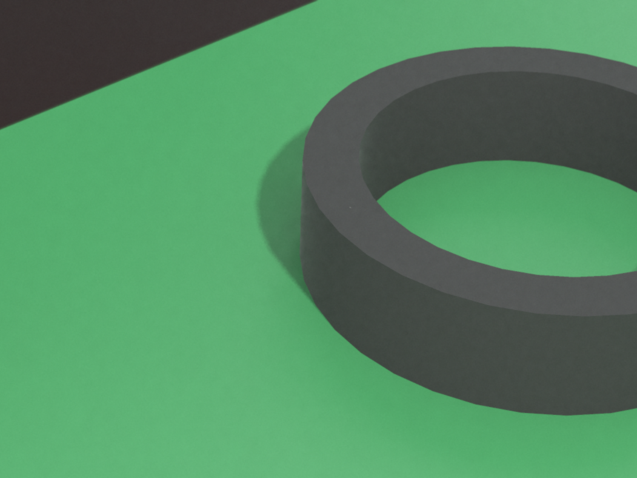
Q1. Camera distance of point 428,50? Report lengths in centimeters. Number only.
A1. 39.2

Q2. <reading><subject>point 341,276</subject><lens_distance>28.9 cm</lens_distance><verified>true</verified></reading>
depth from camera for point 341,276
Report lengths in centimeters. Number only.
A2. 28.9

